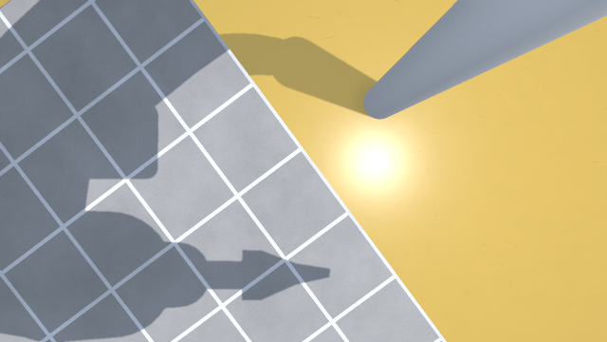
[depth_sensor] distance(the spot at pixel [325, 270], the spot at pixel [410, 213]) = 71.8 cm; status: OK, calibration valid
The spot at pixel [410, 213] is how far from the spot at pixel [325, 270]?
71.8 cm
